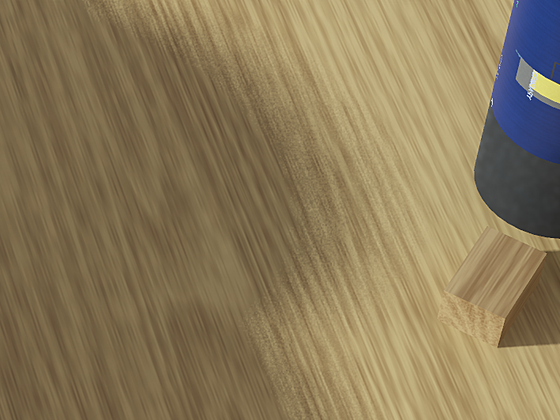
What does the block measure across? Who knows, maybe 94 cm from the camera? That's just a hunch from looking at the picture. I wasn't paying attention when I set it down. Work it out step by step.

Depth: about 104.4 cm
Opposite edges: (460, 266), (522, 306)
Size in pixels = sqrt((522 - 460)^2 + (306 - 266)^2) = 74 px
Focal length: about 2830 px
Physical size = depth * size in pixels / focal length = 104.4 * 74 / 2830 = 2.7 cm
